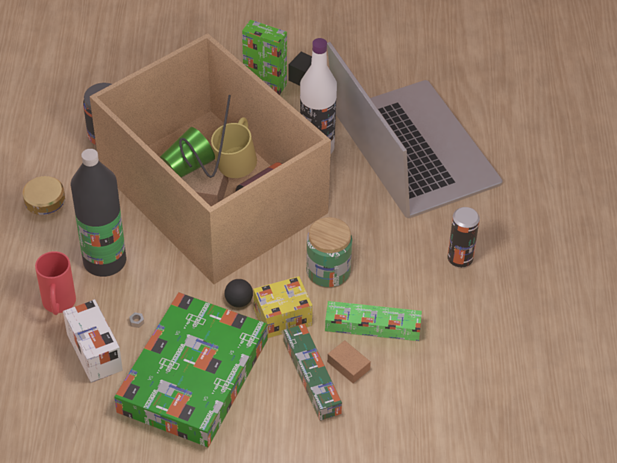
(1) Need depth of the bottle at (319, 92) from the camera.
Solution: Maybe 3.04 metres.
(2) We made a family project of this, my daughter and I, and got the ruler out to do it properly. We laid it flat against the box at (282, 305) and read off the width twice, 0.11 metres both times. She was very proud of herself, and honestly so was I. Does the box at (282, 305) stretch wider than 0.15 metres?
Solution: no
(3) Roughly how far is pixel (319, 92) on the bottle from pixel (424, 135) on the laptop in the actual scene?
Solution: 0.31 metres
